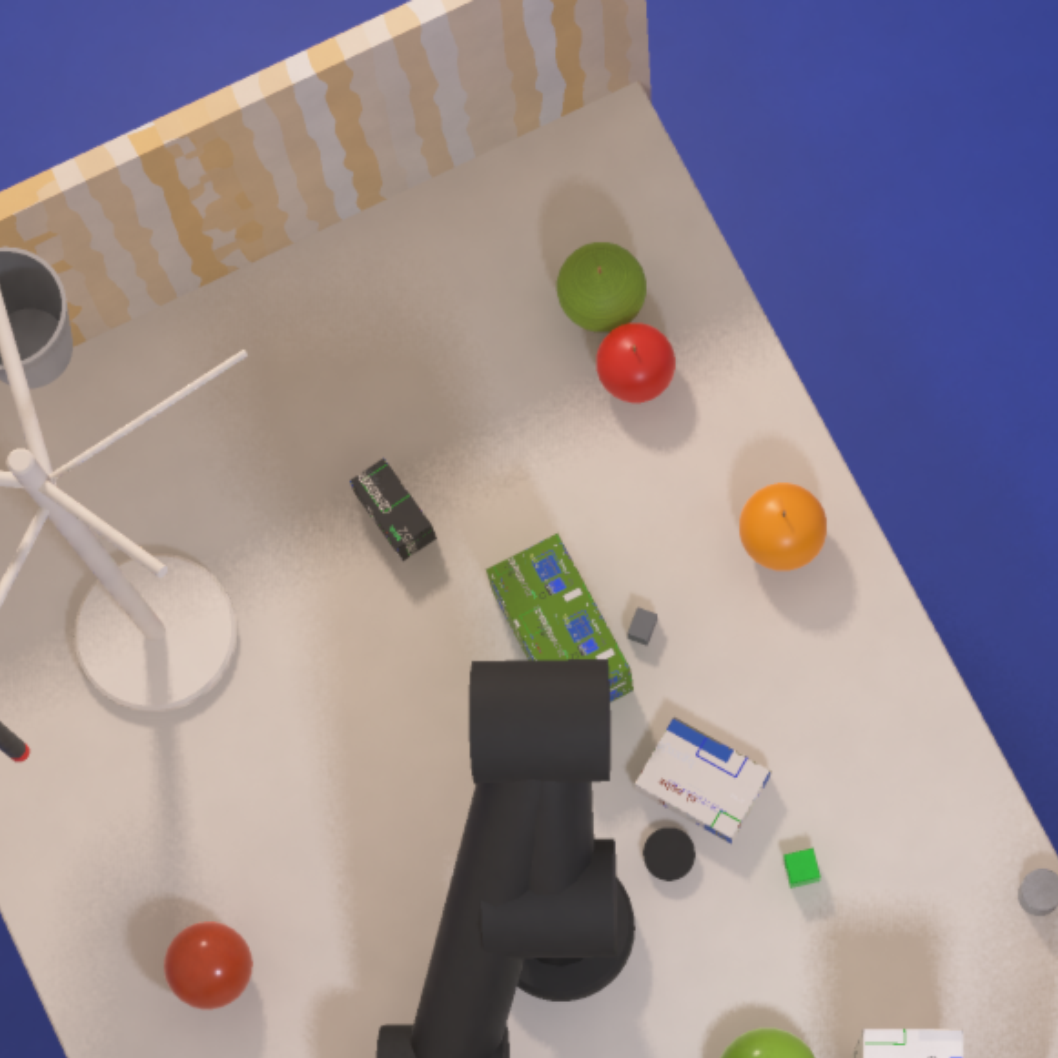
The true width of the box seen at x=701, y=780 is 0.06 metres.
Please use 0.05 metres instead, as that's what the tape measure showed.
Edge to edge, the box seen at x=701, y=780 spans 0.05 metres.
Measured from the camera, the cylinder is 1.8 metres away.
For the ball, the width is 0.05 metres.
